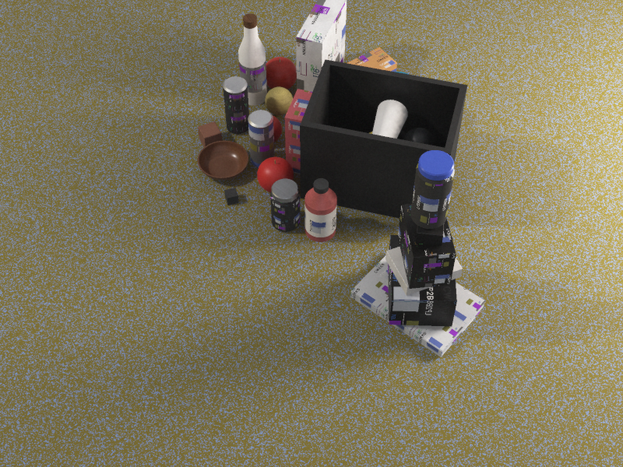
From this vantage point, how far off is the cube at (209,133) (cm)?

220 centimeters

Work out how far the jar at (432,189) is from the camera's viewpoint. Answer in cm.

167 centimeters

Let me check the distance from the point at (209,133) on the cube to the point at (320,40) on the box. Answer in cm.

31 centimeters

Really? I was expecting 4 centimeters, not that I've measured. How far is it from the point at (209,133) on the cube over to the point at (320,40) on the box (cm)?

31 centimeters

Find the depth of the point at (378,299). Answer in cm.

195 centimeters

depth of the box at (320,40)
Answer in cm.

216 centimeters

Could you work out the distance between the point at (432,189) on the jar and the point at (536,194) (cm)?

56 centimeters

